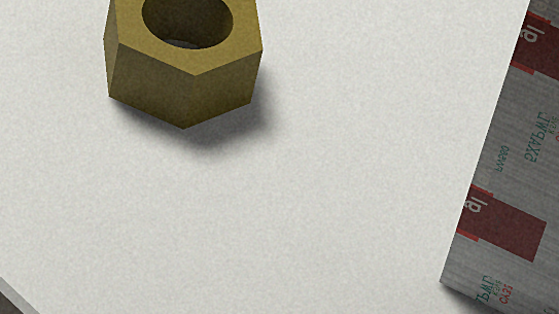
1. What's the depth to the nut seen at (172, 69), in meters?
0.754 meters
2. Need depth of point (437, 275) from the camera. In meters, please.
0.747 meters
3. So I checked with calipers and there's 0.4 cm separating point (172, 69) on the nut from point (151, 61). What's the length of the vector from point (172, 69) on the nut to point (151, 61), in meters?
0.004 meters
